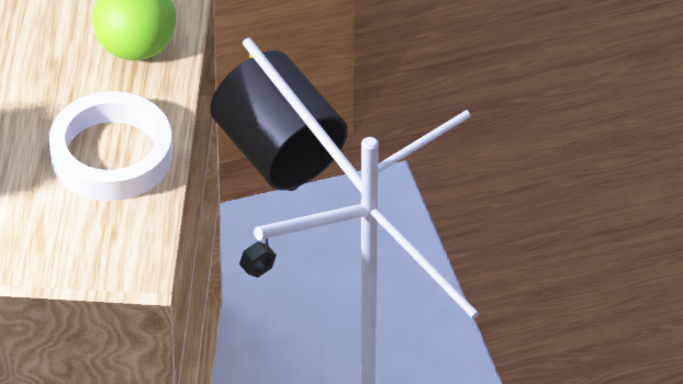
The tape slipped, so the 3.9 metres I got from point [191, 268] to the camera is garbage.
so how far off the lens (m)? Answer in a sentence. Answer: The camera sees point [191, 268] at a depth of 3.8 metres.
